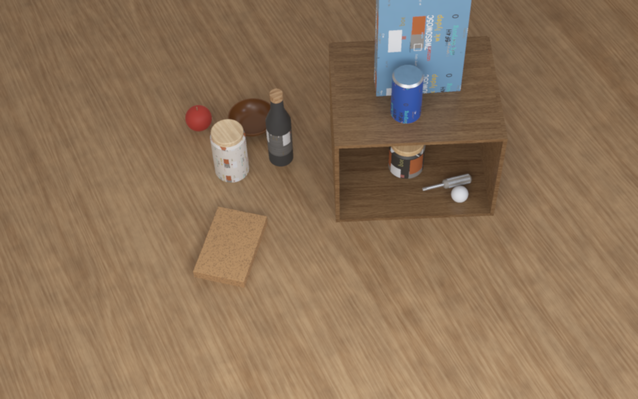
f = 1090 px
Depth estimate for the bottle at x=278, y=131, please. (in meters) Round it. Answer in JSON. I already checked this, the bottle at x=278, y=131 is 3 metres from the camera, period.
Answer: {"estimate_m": 3}
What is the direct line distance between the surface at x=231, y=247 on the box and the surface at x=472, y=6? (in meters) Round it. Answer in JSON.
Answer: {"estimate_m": 1.2}
